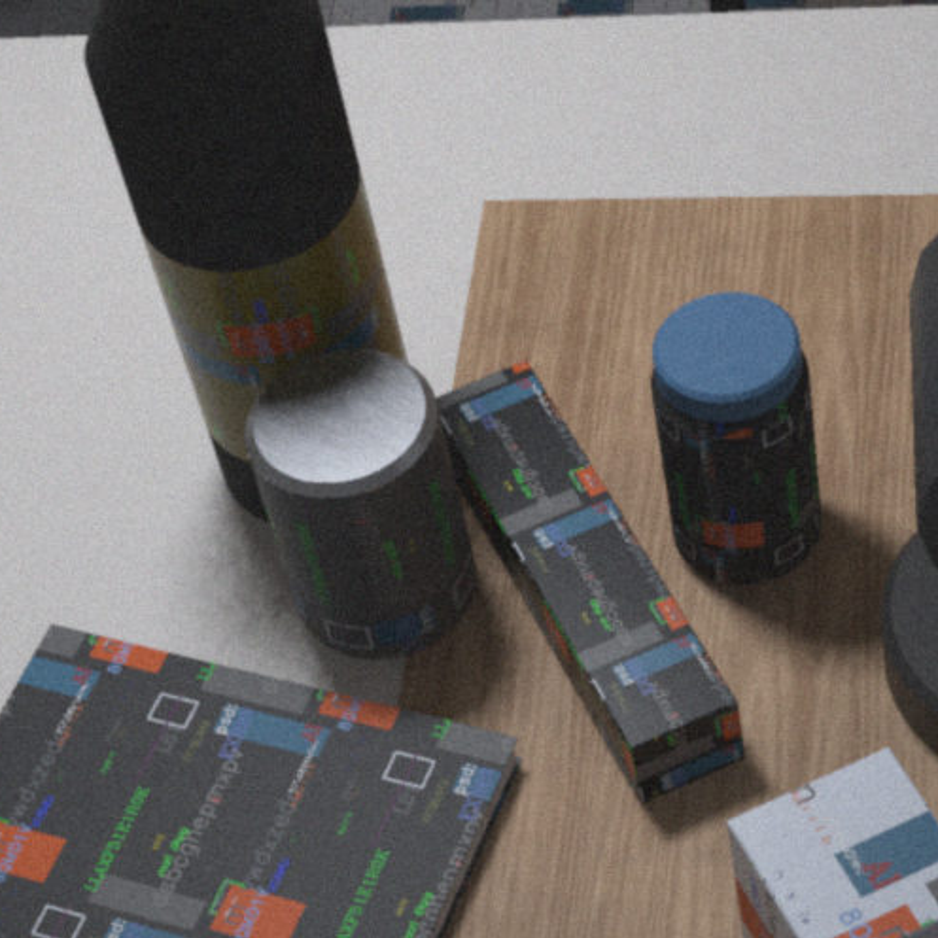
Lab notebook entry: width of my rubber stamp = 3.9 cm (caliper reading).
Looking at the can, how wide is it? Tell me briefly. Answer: In reality, the can is 7.1 cm wide.
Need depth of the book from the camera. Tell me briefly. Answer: The distance between the lens and the book is 109.8 cm.
